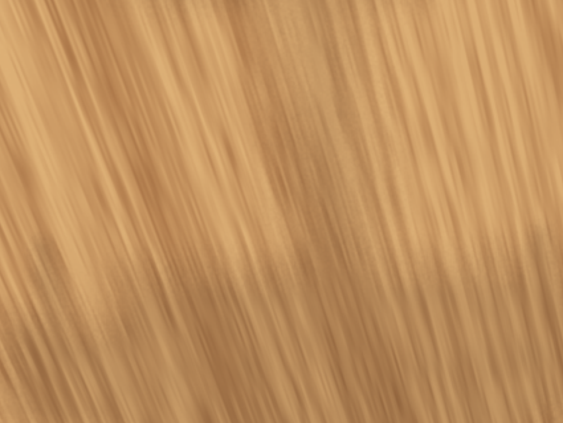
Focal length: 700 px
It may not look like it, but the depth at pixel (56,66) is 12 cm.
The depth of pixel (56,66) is 12 cm.
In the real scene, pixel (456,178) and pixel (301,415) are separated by 5.7 cm, point to point.
